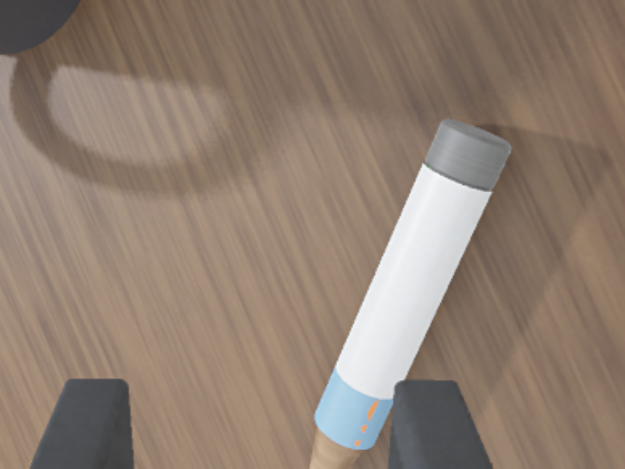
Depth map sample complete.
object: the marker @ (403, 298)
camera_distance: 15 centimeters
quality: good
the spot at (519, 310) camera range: 16 centimeters.
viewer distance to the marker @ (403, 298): 15 centimeters.
